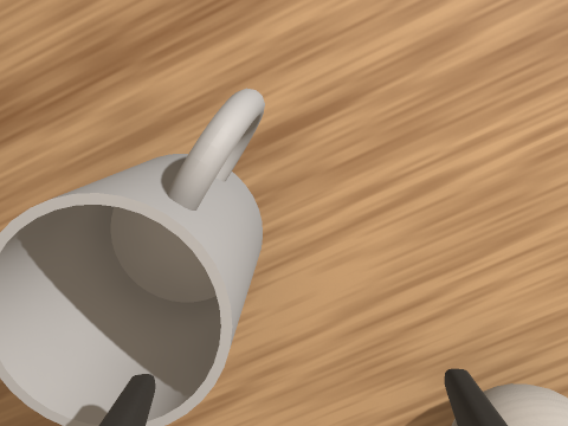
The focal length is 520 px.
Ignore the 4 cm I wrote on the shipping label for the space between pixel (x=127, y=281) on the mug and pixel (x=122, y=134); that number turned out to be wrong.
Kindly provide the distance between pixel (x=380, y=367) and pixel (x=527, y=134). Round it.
12 cm.
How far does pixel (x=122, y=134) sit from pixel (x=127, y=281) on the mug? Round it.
6 cm.
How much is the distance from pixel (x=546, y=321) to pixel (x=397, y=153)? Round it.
10 cm.
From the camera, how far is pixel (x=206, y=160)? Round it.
14 cm.
